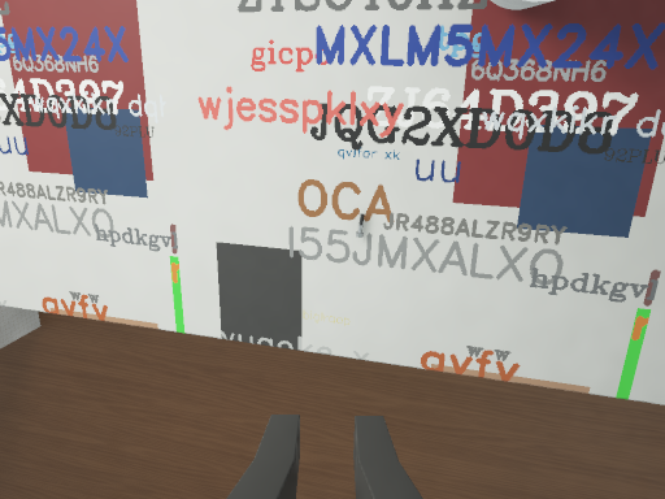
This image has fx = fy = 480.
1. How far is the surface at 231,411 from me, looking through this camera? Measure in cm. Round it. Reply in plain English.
145 centimetres, roughly.
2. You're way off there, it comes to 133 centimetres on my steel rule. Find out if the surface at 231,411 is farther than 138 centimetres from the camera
no
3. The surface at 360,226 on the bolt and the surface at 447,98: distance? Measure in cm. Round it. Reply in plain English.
9 centimetres
